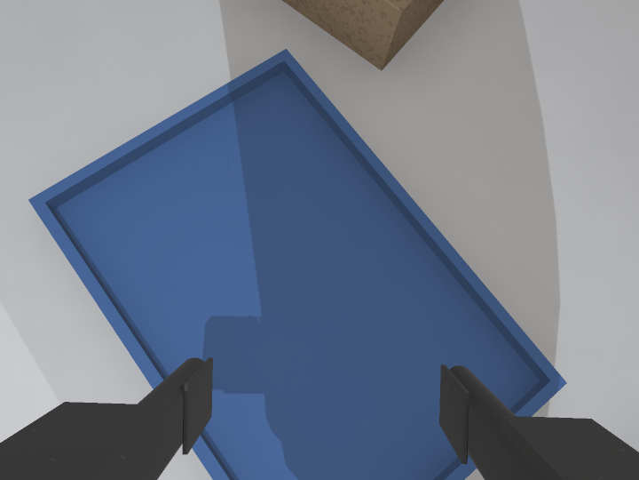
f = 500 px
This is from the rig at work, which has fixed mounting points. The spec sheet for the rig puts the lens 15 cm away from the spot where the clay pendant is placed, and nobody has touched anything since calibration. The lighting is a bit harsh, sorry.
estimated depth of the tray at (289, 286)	26.3 cm
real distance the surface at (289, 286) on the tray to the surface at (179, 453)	9.6 cm
